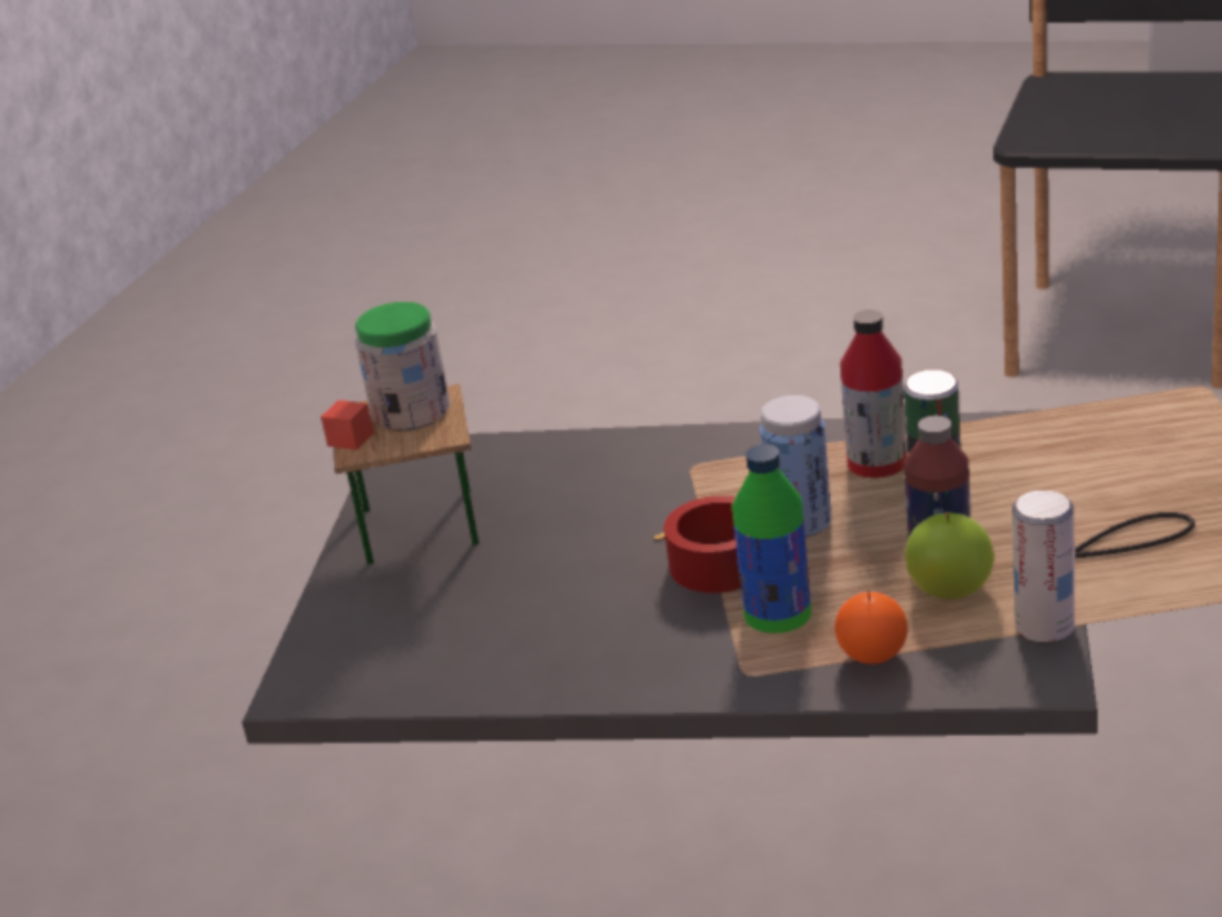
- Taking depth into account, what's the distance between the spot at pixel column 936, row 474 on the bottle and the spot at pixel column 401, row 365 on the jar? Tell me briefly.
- About 0.54 metres apart.
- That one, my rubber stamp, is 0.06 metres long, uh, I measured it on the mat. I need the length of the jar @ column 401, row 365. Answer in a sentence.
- It's 0.13 metres long.
